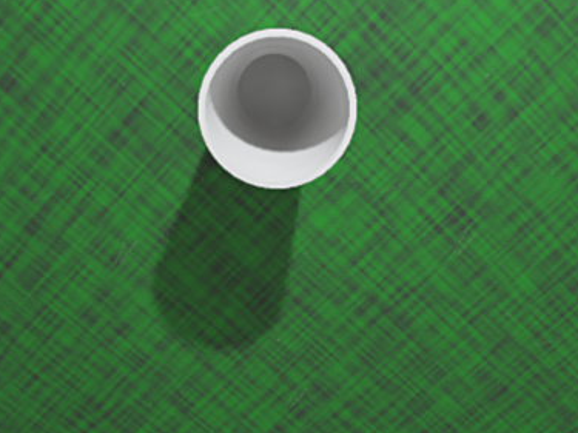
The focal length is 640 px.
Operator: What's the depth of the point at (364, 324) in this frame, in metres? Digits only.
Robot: 0.468
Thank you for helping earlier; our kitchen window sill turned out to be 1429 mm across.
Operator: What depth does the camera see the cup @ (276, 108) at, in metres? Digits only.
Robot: 0.418
